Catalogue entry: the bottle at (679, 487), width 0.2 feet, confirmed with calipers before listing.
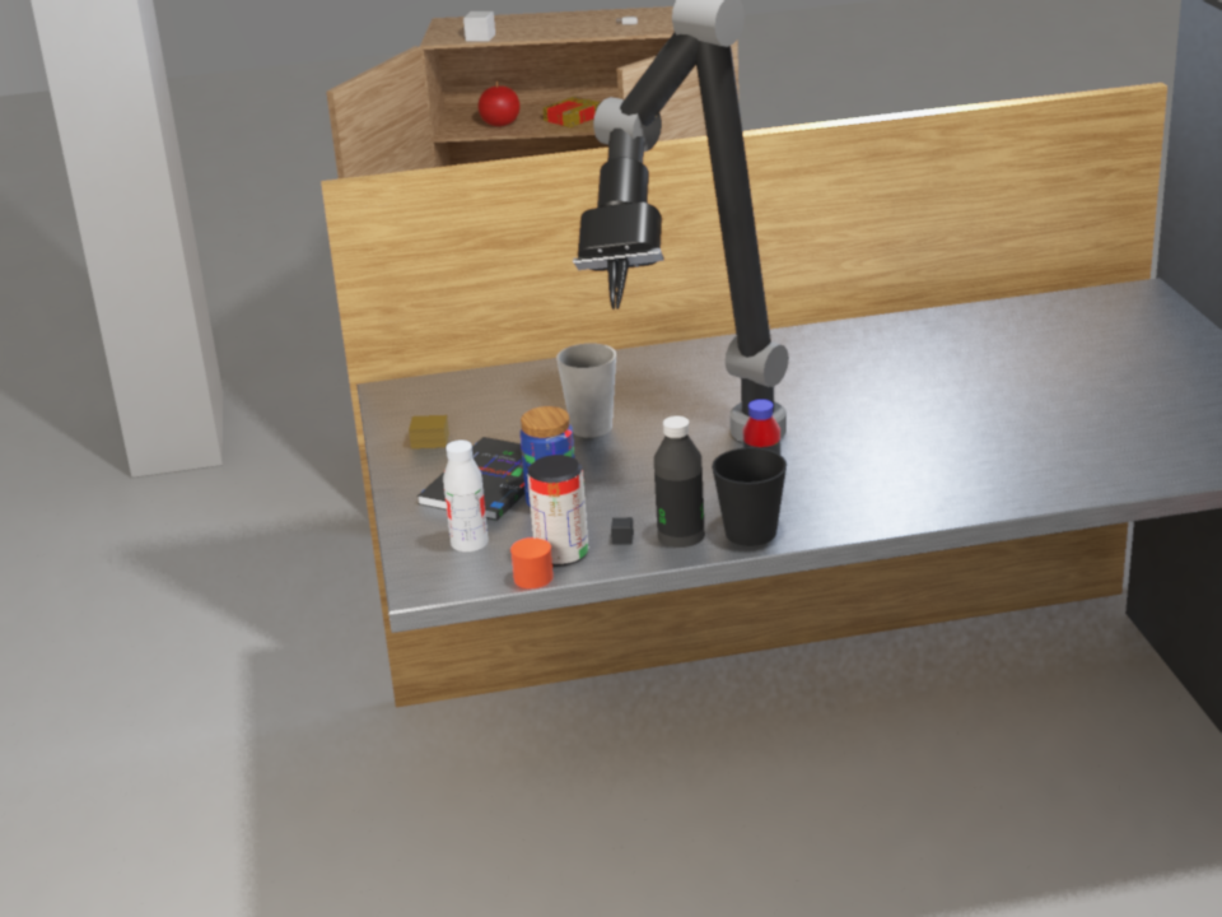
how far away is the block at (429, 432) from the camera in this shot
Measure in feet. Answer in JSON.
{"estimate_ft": 8.8}
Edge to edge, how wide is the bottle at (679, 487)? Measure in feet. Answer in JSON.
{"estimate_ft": 0.2}
